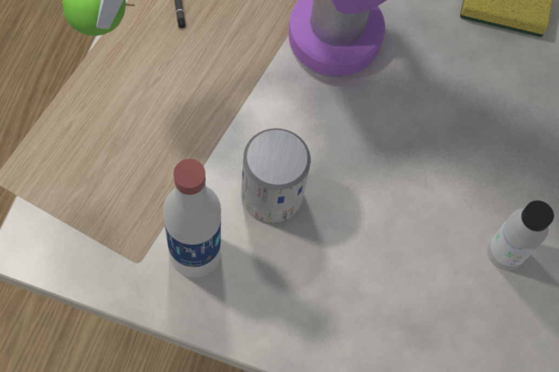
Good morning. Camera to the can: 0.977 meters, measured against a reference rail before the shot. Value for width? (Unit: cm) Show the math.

Distance: about 97.7 cm, as given
Edges: (242, 173), (307, 177)
Apparent span = sqrt((307 - 242)^2 + (177 - 173)^2) = 65 px
Focal length: about 910 px
True span = distance * apparent span / focal length = 97.7 * 65 / 910 = 7.0 cm
